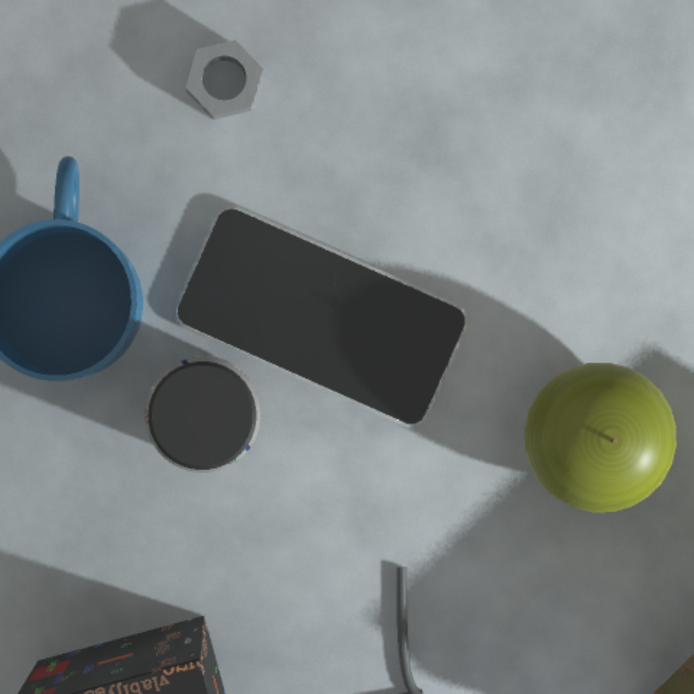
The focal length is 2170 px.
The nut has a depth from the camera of 1209 millimeters.
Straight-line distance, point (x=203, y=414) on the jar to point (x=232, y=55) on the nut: 226 millimeters.
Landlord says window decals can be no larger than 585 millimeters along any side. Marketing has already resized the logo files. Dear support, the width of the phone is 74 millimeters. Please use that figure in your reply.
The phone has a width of 74 millimeters.
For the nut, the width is 38 millimeters.
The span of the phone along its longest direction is 154 millimeters.
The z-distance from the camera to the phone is 1219 millimeters.
